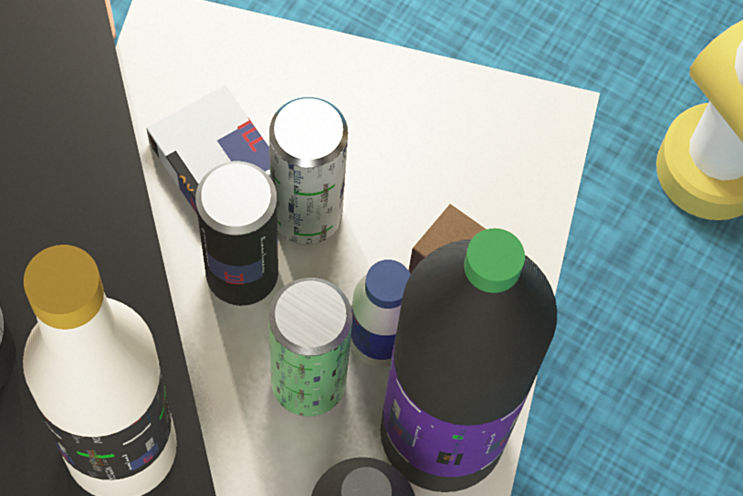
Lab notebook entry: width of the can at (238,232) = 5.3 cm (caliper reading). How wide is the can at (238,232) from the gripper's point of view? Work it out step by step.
Physical size ≈ 5.3 cm (given)
There's nothing to calculate: the width is 5.3 cm.
